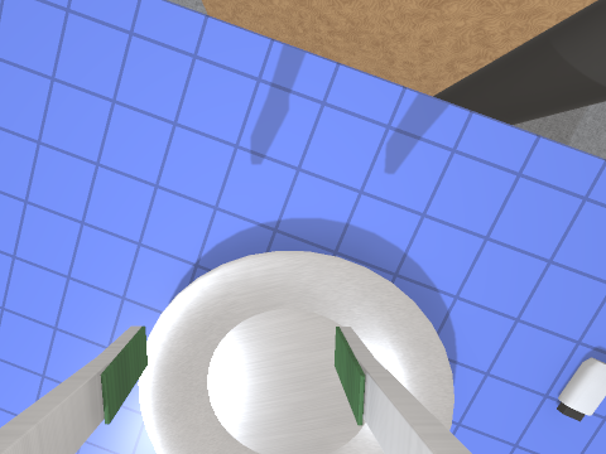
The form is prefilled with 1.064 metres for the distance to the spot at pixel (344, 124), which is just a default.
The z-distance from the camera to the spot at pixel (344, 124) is 0.202 metres.
